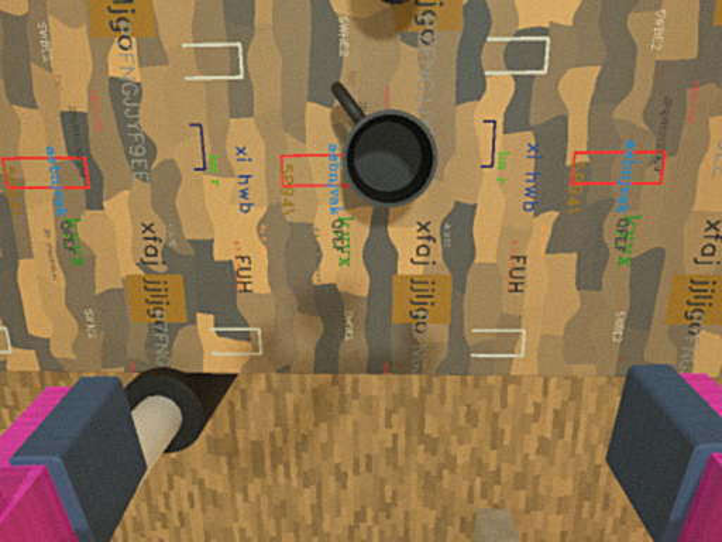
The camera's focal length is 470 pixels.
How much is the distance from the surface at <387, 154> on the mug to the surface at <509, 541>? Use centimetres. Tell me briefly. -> Roughly 139.1 centimeters in a straight line.
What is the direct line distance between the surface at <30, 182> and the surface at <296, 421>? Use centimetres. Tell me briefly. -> Around 117.4 centimeters, point to point.
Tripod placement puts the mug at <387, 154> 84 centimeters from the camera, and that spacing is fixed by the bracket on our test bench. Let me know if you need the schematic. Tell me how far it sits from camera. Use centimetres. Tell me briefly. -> The answer is 84 centimeters.
